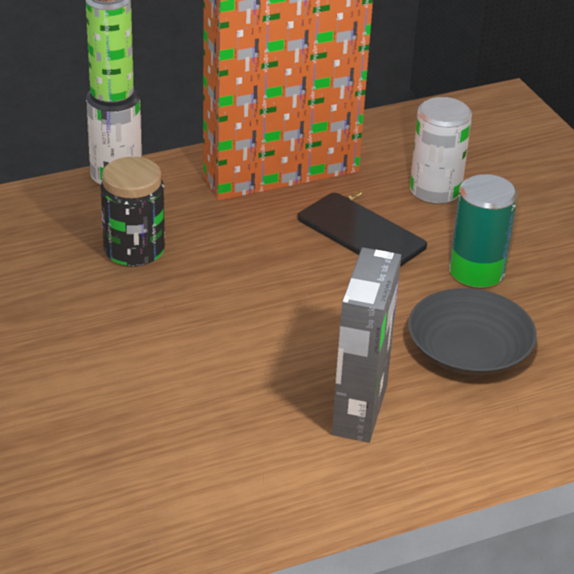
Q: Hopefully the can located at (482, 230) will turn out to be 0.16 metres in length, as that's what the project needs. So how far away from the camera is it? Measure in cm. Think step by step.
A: True size ≈ 13.4 cm
Opposite edges: (473, 287), (491, 175)
Apparent size = √((491 − 473)² + (287 − 175)²) = 113 px
Focal length ≈ 1490 px
Depth = focal length × true size ÷ apparent size = 1490 × 13.4 ÷ 113 = 176.7 cm
